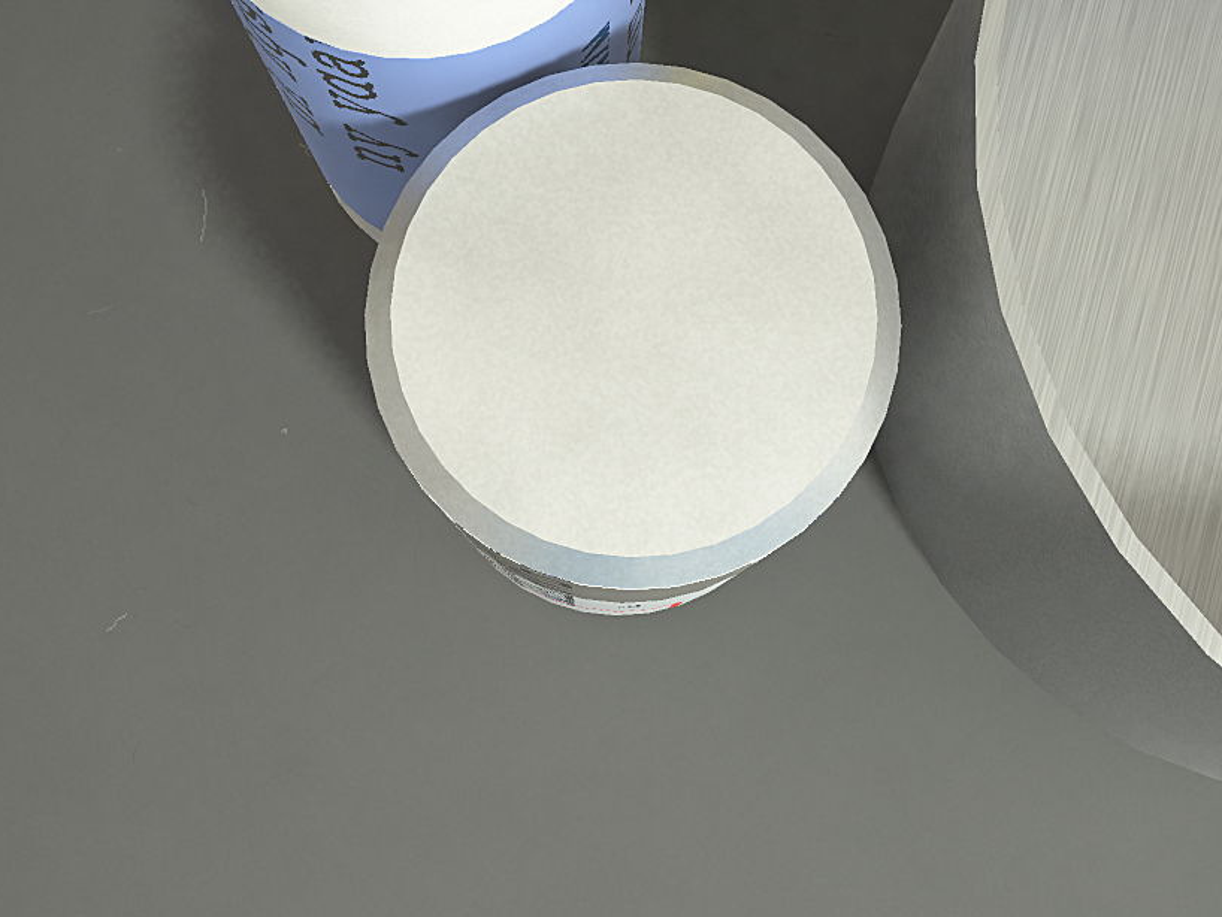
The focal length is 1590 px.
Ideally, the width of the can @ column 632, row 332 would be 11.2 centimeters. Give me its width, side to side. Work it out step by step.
Distance ≈ 21.8 cm
Opposite edges: (412, 473), (853, 179)
Size in pixels = √((853 − 412)² + (473 − 179)²) = 530 px
Real size = distance × size in pixels / focal length = 21.8 × 530 / 1590 = 7.3 cm
